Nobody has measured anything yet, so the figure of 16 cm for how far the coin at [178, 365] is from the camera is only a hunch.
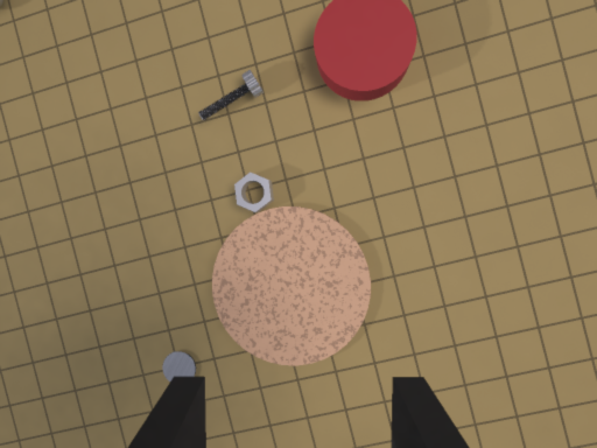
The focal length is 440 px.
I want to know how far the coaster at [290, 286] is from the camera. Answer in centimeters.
That's 25 cm.
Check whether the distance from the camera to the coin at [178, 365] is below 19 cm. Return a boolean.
False
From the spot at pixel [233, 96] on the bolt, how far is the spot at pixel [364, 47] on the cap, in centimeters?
7 cm or so.
